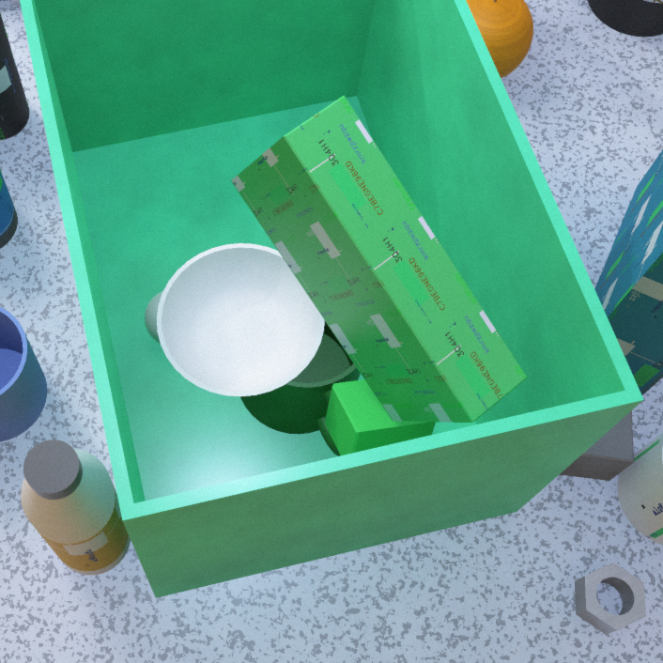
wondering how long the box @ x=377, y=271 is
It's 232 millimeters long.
232 millimeters.

